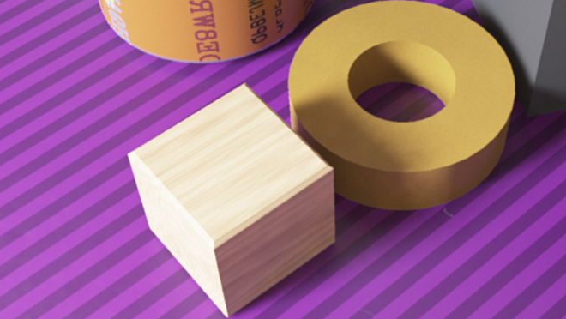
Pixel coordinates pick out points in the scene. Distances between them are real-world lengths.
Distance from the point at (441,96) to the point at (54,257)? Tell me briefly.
Around 5 inches.
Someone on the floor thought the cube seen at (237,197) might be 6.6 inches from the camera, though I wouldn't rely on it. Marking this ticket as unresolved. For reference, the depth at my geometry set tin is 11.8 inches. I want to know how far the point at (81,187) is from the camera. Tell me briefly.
I'd estimate 11.8 inches.
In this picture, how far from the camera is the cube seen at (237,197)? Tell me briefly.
The camera is 9.8 inches from the cube seen at (237,197).
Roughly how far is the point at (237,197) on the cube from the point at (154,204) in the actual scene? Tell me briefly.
My estimate is 1.1 inches.
